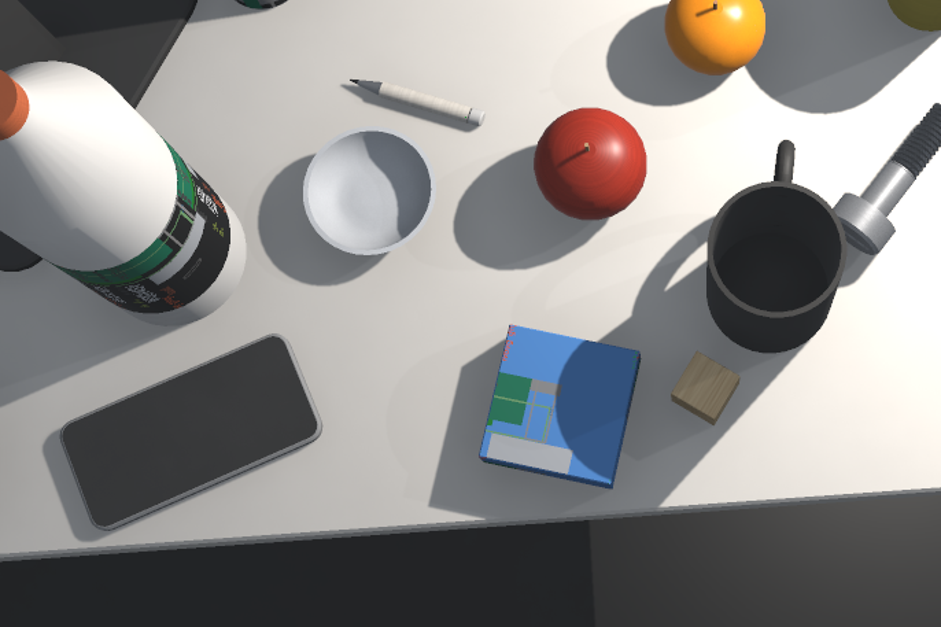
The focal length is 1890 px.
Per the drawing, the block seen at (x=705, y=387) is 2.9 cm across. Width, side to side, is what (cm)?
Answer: 2.9 centimetres
